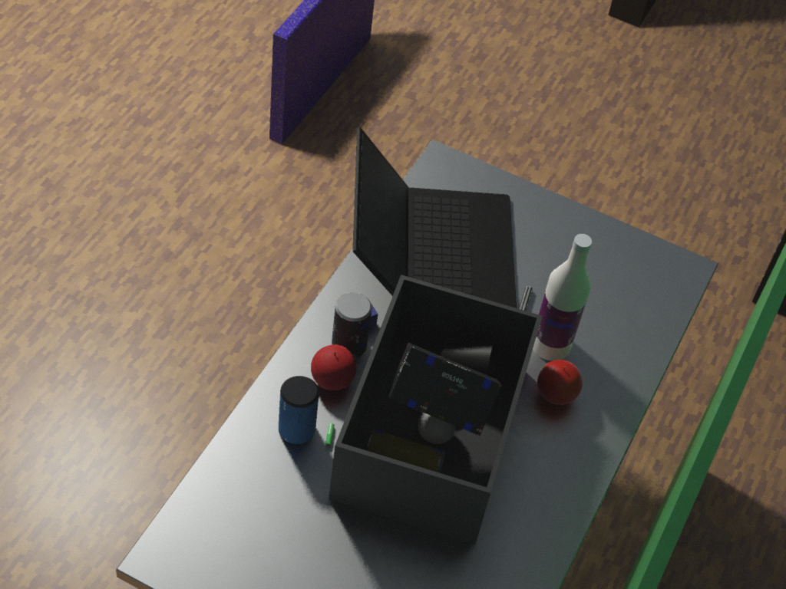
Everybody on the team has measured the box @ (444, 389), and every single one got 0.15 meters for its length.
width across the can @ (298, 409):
0.06 meters.
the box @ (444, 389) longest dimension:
0.15 meters.
